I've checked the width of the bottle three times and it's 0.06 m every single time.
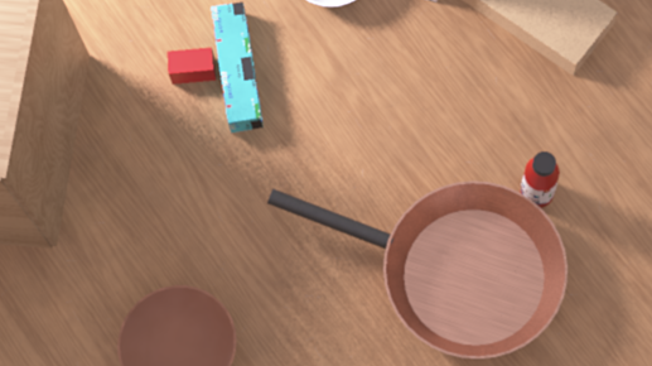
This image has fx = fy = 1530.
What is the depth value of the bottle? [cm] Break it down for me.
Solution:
Physical span ≈ 6.0 cm (from the question)
Opposite edges: (523, 174), (556, 182)
Span in pixels = √((556 - 523)² + (182 - 174)²) = 34 px
Distance = focal length × physical span / span in pixels = 1530 × 6.0 / 34 = 270.0 cm
